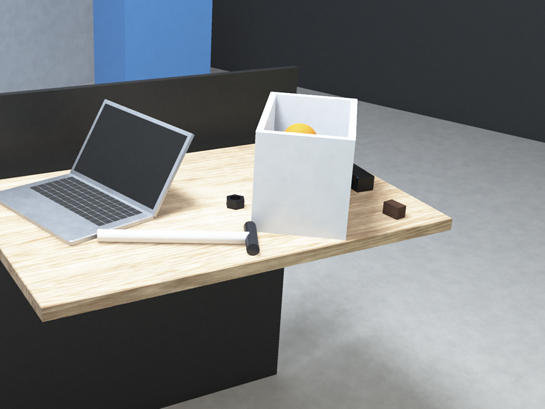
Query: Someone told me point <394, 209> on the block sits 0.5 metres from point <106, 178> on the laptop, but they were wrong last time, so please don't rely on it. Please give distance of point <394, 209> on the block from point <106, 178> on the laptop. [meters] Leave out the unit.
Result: 0.65
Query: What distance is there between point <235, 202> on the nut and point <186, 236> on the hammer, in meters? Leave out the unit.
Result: 0.21
